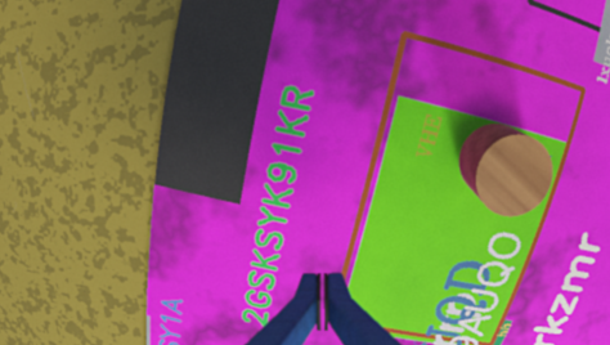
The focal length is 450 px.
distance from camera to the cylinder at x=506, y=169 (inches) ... 6.2
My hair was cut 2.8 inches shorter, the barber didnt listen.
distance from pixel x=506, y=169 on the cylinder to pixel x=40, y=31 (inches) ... 8.7
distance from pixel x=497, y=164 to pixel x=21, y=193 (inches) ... 9.3
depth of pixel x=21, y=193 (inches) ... 8.3
